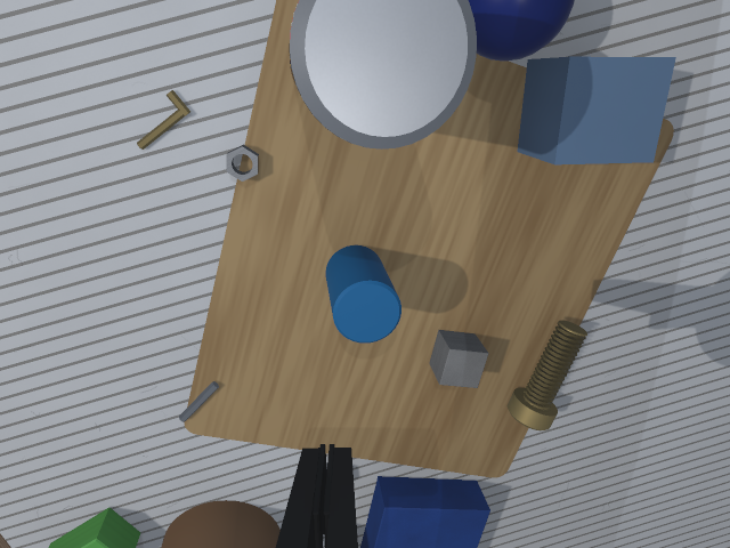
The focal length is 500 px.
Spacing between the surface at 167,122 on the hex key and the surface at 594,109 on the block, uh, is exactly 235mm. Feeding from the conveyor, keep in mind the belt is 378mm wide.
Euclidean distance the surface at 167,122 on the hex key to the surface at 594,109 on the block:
235mm.
